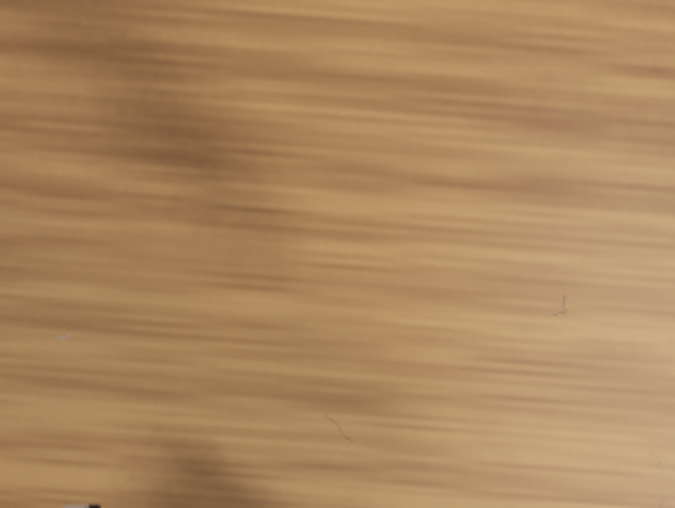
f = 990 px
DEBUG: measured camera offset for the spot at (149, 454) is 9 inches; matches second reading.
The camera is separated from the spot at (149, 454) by 9 inches.
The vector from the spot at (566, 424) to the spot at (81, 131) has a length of 5 inches.
